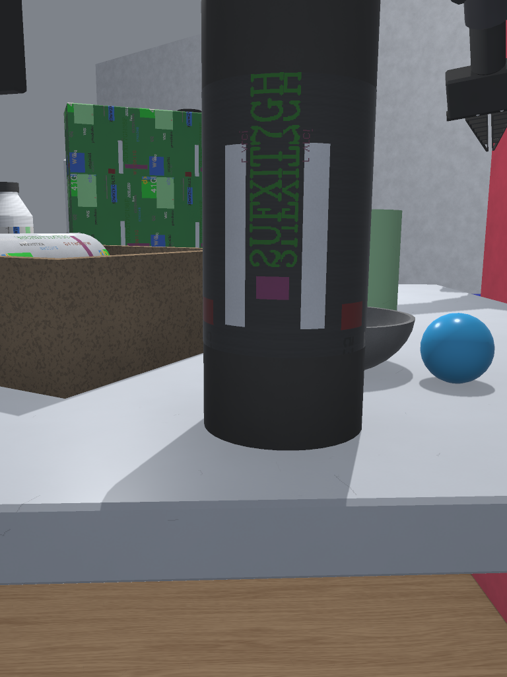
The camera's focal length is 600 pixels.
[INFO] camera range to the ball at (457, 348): 34.2 centimetres.
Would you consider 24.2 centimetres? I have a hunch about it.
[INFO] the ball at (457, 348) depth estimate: 34.2 centimetres.
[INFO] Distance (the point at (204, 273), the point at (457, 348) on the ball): 16.2 centimetres.
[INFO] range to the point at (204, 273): 26.5 centimetres.
